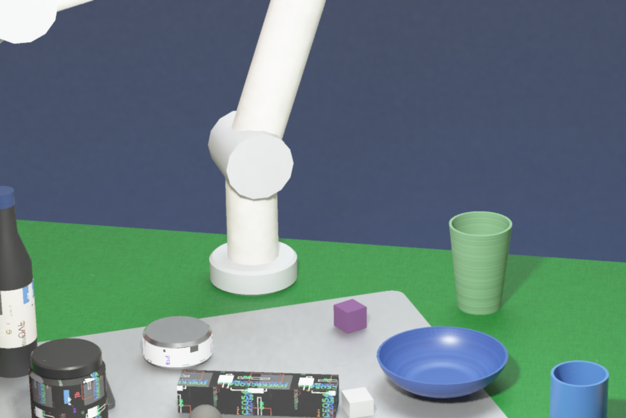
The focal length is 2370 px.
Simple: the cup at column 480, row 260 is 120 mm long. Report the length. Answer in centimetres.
12
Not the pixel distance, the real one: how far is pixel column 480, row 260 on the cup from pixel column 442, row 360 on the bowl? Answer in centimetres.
15
